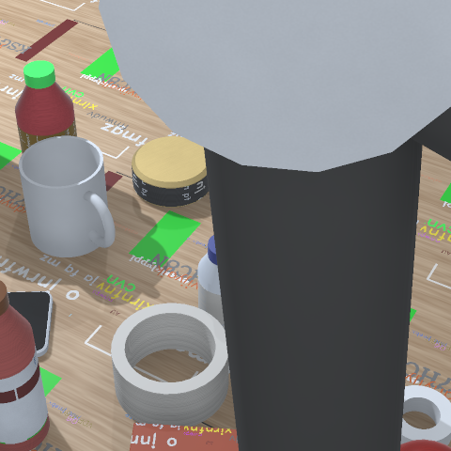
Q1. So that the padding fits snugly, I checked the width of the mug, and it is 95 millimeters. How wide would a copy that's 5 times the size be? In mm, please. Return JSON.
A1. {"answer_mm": 475}

